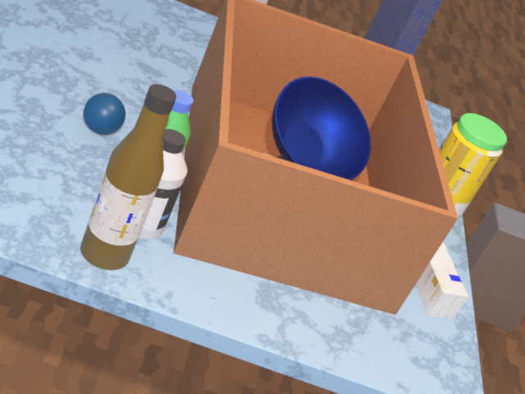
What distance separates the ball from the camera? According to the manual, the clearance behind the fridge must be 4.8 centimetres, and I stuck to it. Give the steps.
Real size ≈ 5.4 cm
Opposite edges: (84, 113), (125, 113)
Apparent size = 125 − 84 = 41 px
Focal length ≈ 920 px
Distance from the camera = focal length × real size ÷ apparent size = 920 × 5.4 ÷ 41 = 121.2 cm
